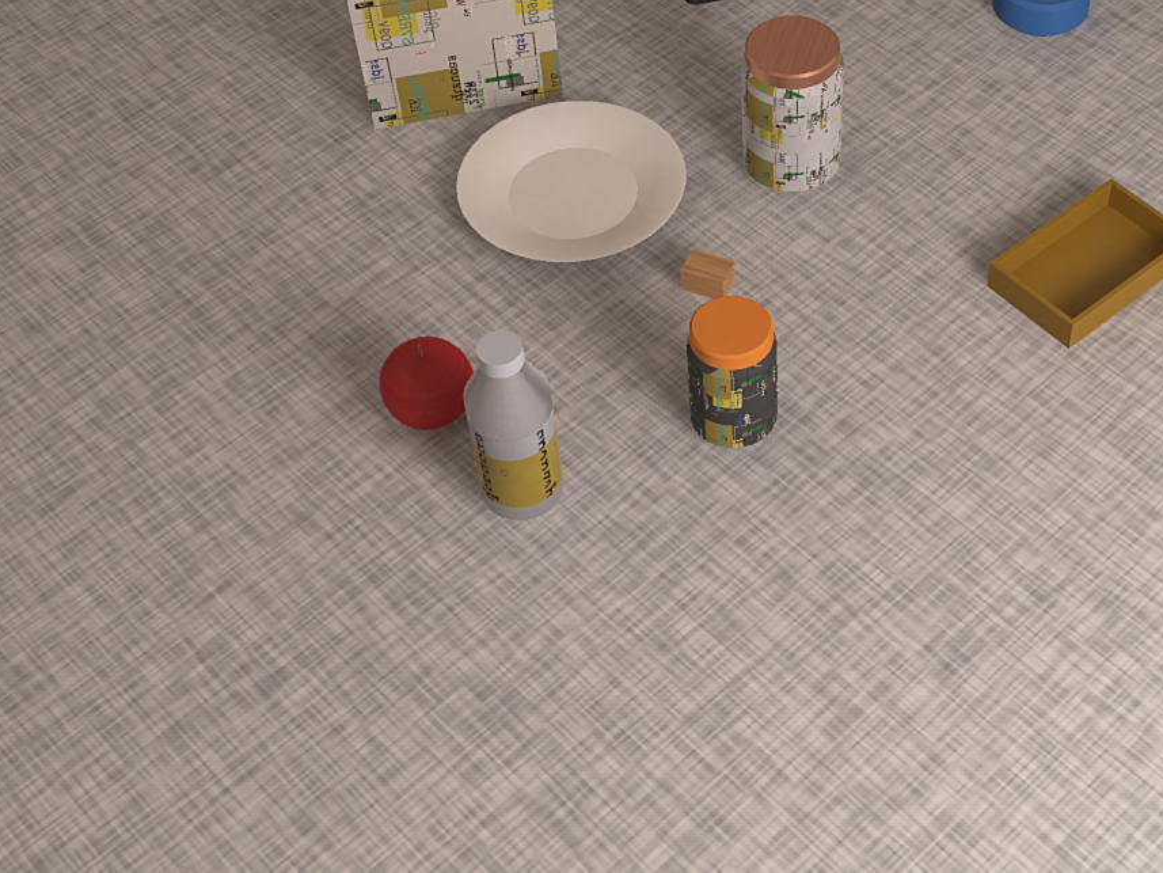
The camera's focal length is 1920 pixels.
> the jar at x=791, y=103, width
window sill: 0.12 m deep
0.08 m.
